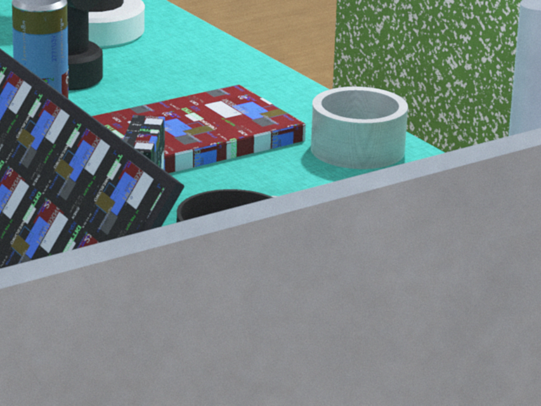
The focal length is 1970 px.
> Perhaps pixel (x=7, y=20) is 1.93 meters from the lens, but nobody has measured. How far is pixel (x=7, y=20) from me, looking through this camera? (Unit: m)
2.239 m
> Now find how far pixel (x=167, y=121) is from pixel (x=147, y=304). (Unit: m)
0.882 m
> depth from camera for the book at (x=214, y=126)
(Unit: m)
1.929 m
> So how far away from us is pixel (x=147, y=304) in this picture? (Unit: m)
1.066 m
